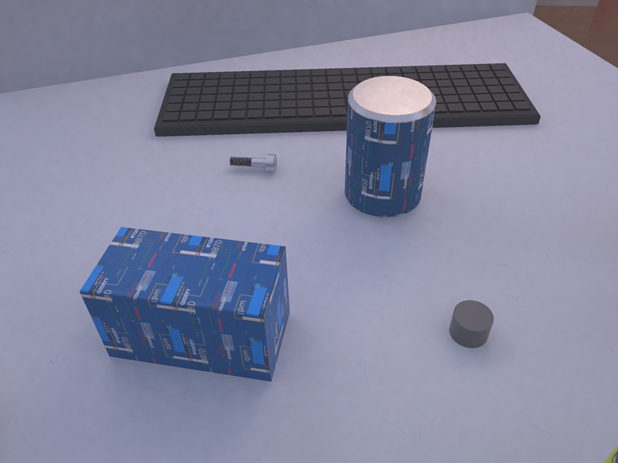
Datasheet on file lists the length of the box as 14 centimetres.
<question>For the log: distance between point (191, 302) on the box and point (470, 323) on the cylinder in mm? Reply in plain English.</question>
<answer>Point (191, 302) on the box and point (470, 323) on the cylinder are 194mm apart.</answer>
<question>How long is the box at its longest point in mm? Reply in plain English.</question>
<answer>The true length of the box, not its pixel size, is 140mm.</answer>
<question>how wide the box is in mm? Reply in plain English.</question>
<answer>Edge to edge, the box spans 93mm.</answer>
